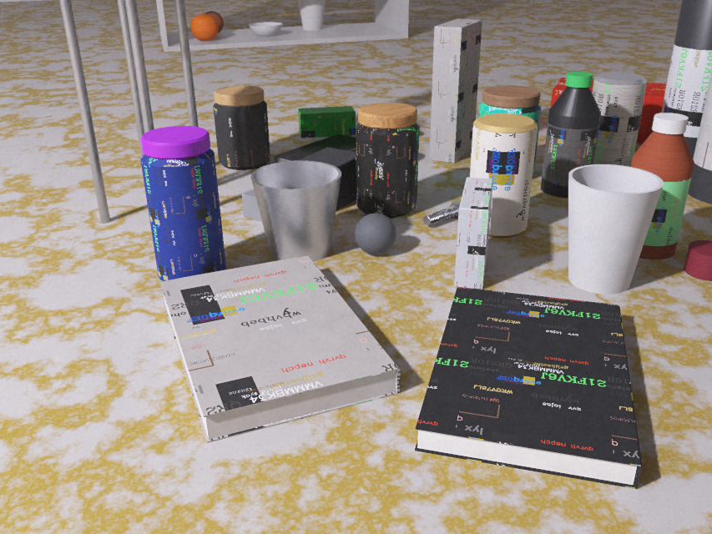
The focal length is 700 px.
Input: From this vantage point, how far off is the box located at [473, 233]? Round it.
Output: about 63 cm
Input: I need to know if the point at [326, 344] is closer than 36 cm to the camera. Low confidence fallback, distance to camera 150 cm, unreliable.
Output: no
